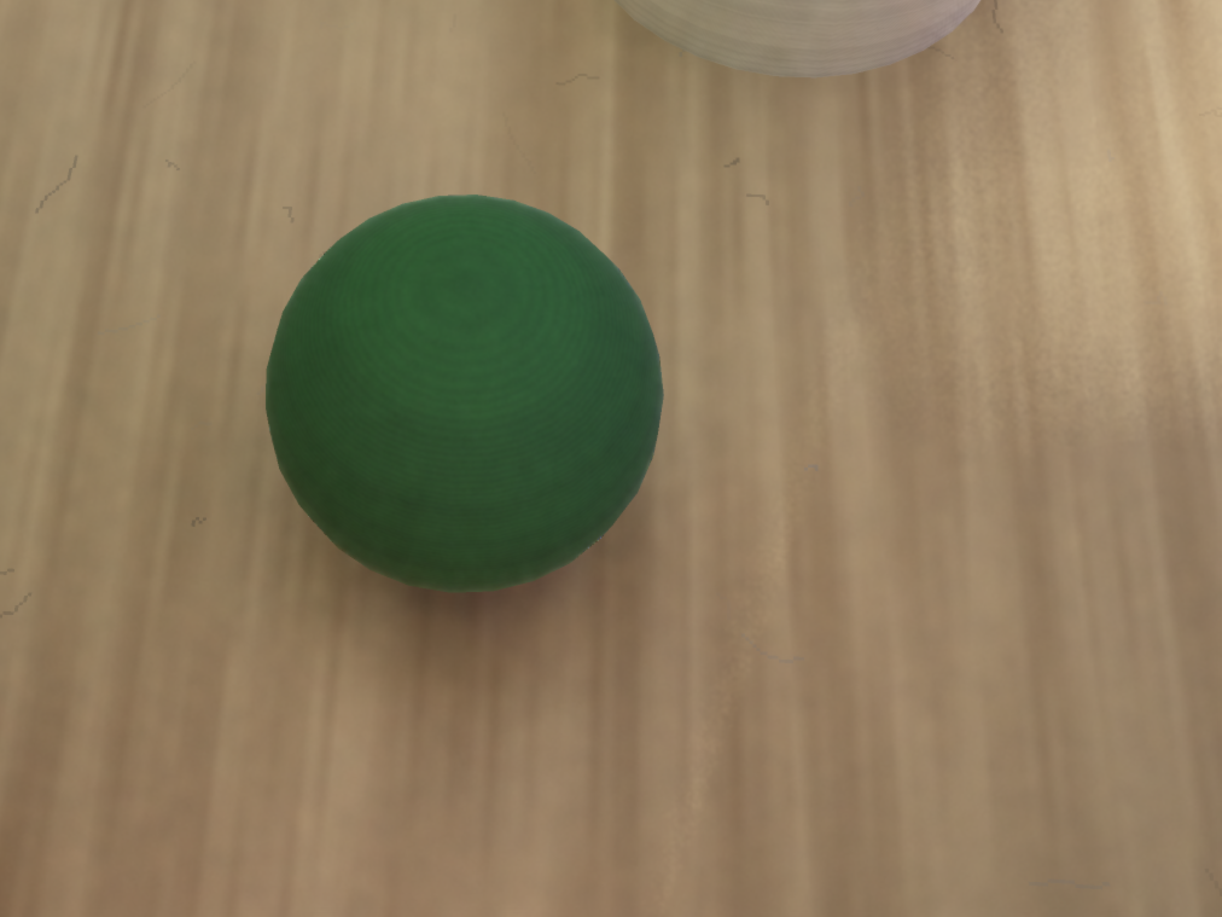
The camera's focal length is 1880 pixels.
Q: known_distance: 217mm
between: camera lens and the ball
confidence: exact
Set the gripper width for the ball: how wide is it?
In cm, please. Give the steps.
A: Depth = 21.7 cm (from the question)
Opposite edges: (324, 534), (604, 253)
Size in pixels = sqrt((604 - 324)**2 + (534 - 253)**2) = 397 px
Actual size = depth * size in pixels / focal length = 21.7 * 397 / 1880 = 4.6 cm
